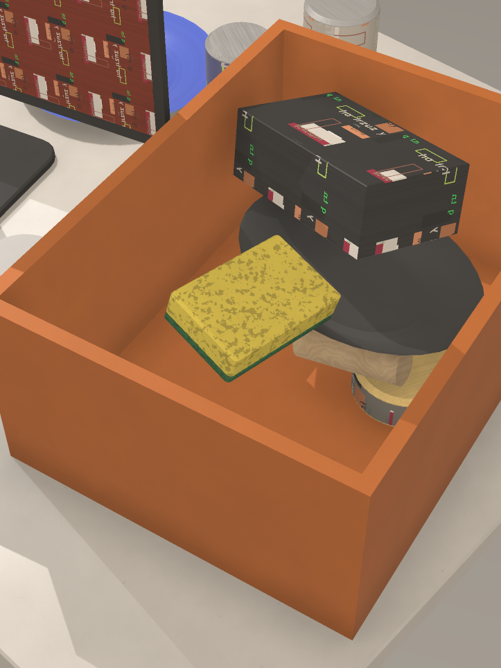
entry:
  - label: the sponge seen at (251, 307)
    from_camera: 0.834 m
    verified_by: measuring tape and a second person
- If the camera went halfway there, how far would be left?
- 0.417 m
